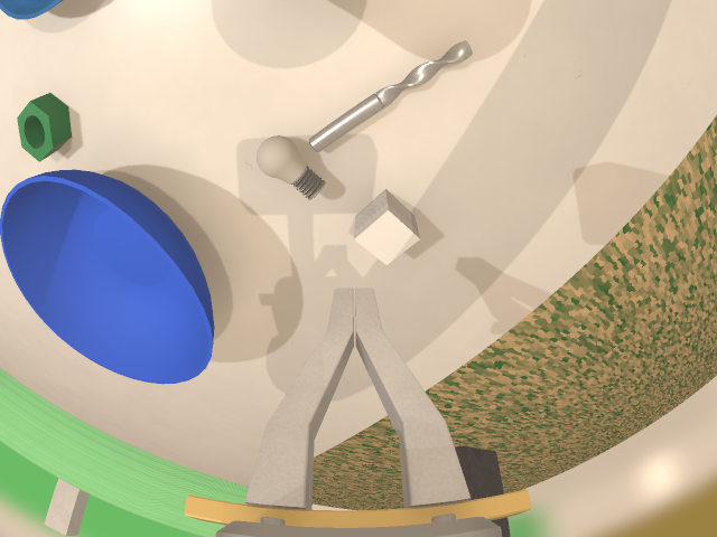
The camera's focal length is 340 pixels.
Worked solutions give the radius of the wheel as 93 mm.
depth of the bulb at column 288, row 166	162 mm
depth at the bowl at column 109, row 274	230 mm
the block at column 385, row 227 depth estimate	177 mm
